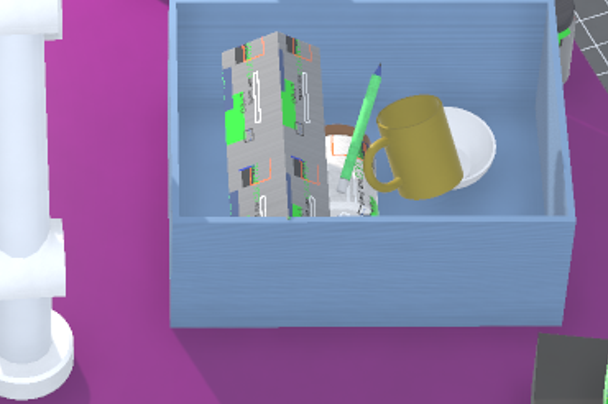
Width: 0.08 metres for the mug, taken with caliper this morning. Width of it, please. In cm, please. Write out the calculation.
True span: about 8.0 cm (as stated)
There's nothing to calculate: the width is 8.0 cm.
